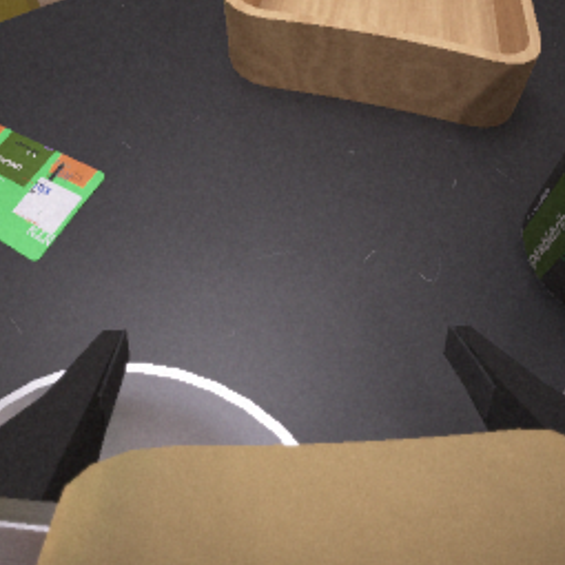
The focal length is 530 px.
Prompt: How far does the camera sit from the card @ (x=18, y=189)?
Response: 23.5 centimetres.

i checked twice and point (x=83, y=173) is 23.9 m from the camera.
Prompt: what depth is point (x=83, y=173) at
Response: It looks closer to 23.9 centimetres, so I'd double-check that 23.9 m.

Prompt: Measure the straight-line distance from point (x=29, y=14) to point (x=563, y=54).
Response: 35.4 centimetres.

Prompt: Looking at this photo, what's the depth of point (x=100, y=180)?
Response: 23.7 centimetres.

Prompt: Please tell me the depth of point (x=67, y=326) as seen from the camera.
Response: 20.6 centimetres.

